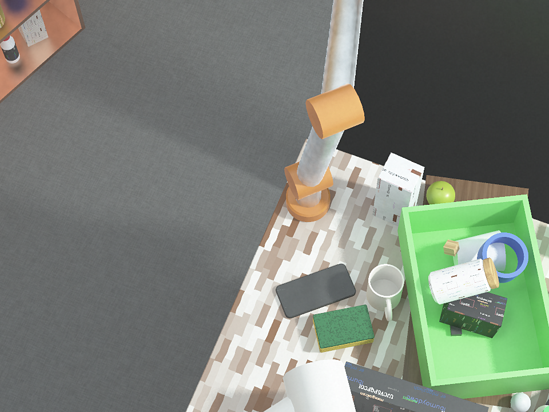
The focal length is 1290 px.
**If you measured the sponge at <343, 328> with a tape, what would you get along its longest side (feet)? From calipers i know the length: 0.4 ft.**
0.4 ft.

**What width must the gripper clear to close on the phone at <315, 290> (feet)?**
0.3 ft.

